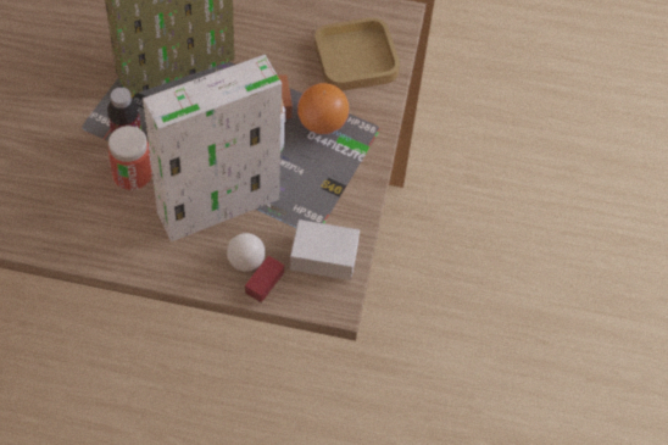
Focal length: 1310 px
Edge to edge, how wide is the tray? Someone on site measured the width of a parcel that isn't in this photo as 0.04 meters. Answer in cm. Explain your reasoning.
Depth ≈ 219.4 cm
Edge pixels: (318, 60), (394, 47)
Span in pixels = sqrt((394 - 318)^2 + (60 - 47)^2) = 77 px
True span = depth * span in pixels / focal length = 219.4 * 77 / 1310 = 12.9 cm
